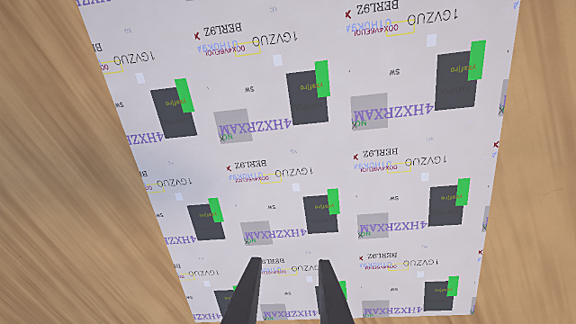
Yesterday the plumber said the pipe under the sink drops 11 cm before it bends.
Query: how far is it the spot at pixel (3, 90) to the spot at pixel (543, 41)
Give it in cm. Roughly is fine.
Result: 29 cm.
